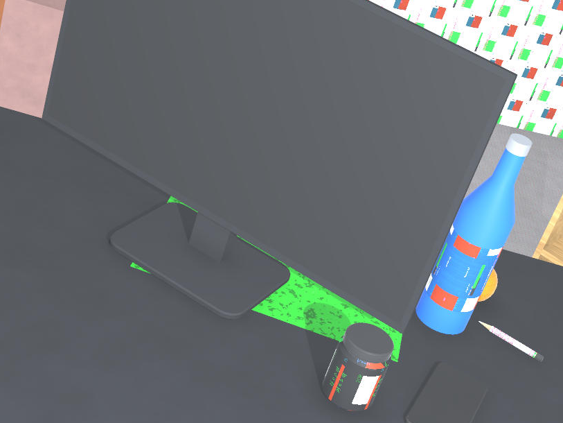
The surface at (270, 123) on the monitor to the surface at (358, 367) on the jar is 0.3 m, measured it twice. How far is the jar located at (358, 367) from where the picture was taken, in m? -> Roughly 1.28 m.
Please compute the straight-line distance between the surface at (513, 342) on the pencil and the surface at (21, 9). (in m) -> Roughly 1.72 m.
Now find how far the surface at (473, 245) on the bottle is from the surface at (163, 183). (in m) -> Roughly 0.39 m.
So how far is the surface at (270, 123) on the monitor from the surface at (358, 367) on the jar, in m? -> 0.3 m.
